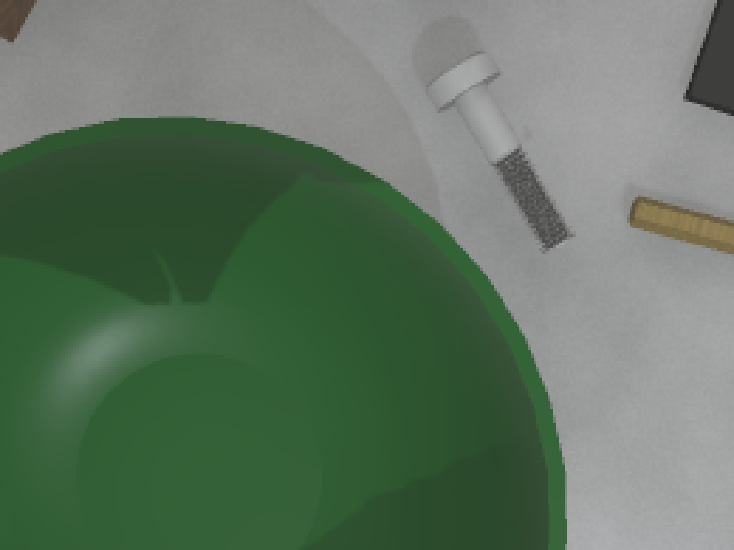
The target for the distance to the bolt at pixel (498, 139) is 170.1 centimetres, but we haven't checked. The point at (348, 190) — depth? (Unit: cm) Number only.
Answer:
20.2
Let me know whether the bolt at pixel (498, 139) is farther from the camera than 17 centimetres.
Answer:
yes
